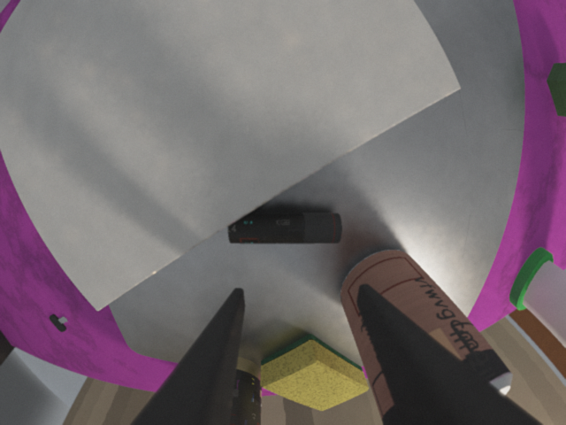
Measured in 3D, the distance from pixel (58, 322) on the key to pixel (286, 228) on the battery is 0.32 metres.
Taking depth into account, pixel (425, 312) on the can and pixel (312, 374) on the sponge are 0.12 metres apart.
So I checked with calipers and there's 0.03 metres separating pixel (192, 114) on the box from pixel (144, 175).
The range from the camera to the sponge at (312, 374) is 0.15 metres.
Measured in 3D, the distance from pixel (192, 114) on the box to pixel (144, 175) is 0.03 metres.
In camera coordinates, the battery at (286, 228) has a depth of 0.12 metres.
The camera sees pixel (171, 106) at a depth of 0.07 metres.
